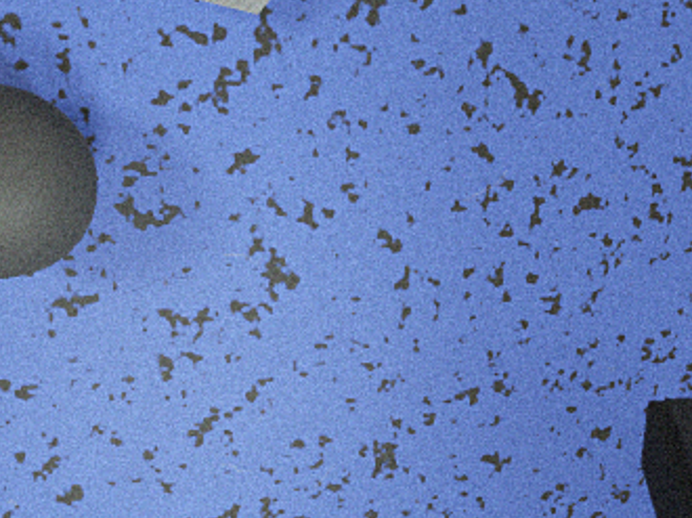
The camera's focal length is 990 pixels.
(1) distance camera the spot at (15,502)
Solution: About 273 mm.
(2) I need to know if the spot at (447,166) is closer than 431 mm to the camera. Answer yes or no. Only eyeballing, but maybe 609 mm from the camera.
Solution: yes
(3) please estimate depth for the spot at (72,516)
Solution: I'd say 277 mm.
